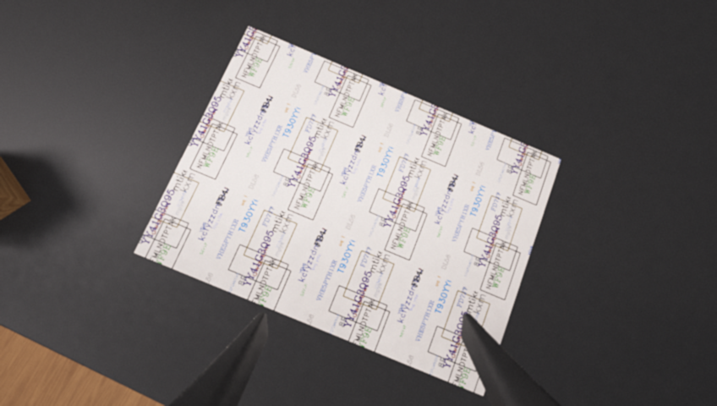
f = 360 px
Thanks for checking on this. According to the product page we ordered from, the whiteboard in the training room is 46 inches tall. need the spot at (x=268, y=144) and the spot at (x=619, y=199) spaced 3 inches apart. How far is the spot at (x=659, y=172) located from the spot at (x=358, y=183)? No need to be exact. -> 11 inches
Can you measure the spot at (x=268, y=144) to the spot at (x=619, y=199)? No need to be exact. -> 12 inches
